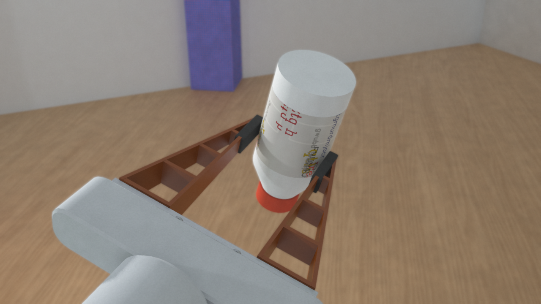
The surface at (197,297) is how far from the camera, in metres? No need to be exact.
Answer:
0.23 meters
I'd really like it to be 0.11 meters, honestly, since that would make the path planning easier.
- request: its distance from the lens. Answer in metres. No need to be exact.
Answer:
0.23 meters
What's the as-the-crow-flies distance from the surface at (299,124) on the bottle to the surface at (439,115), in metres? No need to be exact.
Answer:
2.38 meters
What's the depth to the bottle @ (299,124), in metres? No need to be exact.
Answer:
0.32 meters
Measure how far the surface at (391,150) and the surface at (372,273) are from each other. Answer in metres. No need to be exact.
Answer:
0.81 meters
